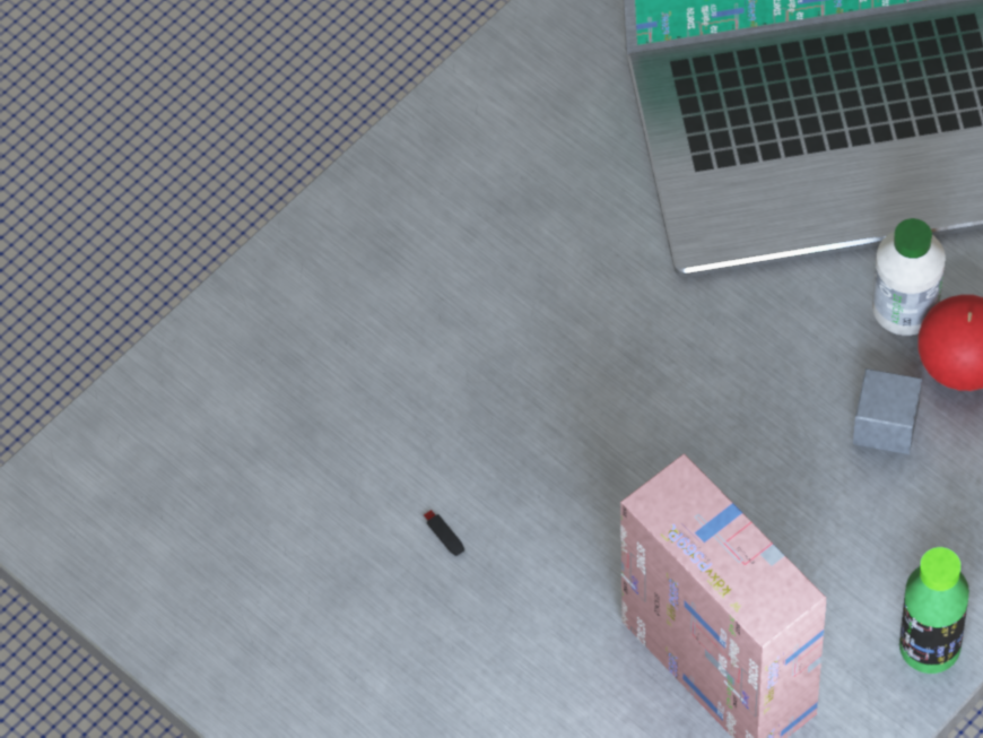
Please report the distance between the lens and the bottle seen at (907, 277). 3.4 meters
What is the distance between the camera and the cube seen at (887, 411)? 3.38 meters
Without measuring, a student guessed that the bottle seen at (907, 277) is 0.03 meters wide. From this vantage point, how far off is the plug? 3.36 meters
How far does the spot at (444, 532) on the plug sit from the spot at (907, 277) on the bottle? 0.42 meters
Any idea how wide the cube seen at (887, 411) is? 0.05 meters
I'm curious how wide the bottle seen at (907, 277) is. 0.05 meters
